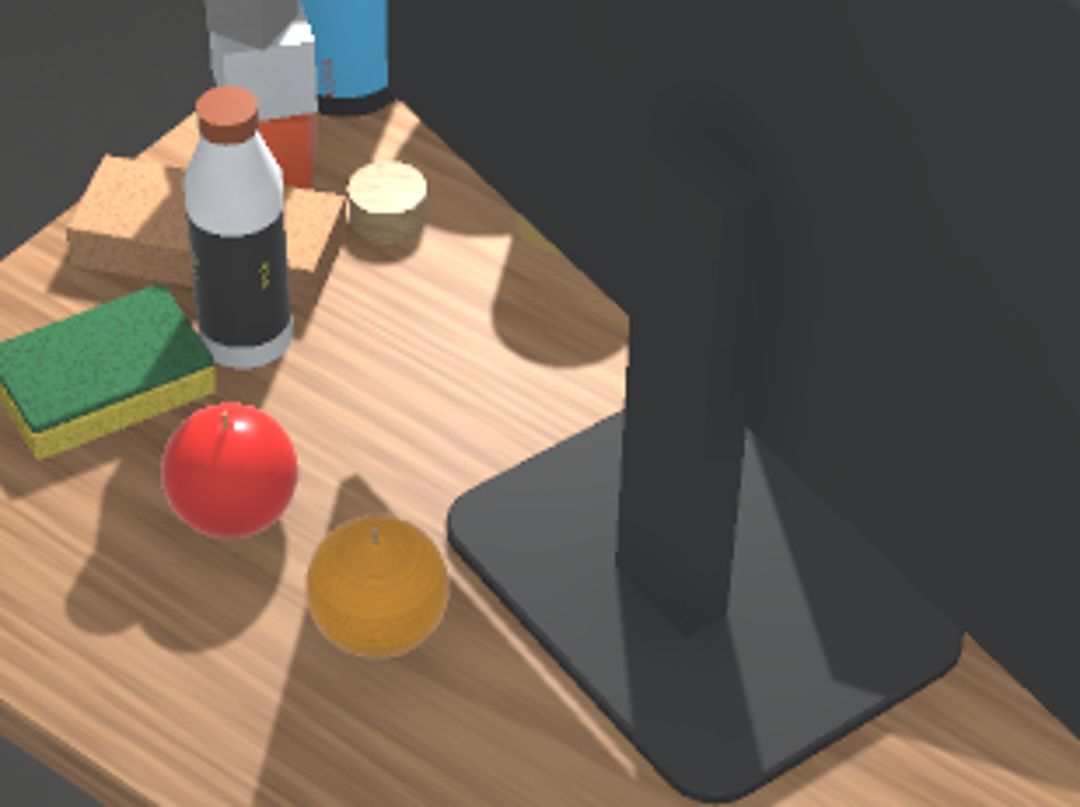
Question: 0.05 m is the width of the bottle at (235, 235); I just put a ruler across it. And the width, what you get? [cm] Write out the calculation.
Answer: Real size = 5.0 cm (your figure)
So the width is 5.0 cm.
